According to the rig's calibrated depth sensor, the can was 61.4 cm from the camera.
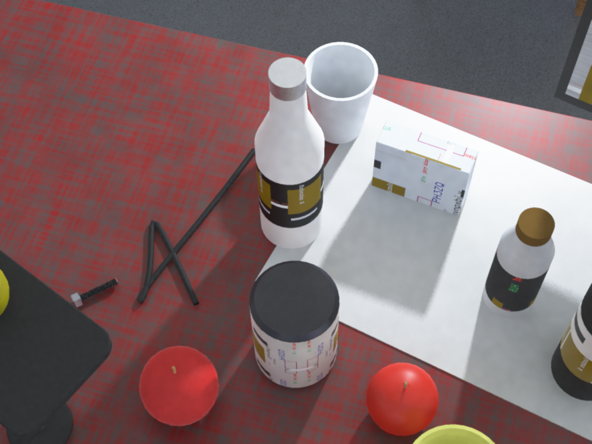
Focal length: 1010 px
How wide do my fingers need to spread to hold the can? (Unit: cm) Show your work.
Depth = 61.4 cm (given)
Opposite edges: (251, 324), (338, 324)
Size in the image = 338 - 251 = 87 px
Actual size = depth * size in the image / focal length = 61.4 * 87 / 1010 = 5.3 cm
